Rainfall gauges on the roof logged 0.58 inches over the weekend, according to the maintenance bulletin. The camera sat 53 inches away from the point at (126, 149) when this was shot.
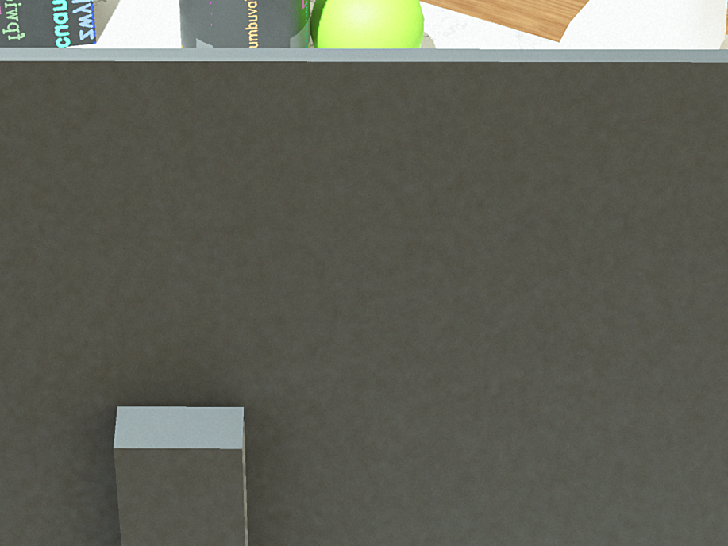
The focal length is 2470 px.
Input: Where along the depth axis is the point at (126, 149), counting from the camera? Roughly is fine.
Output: 53 inches
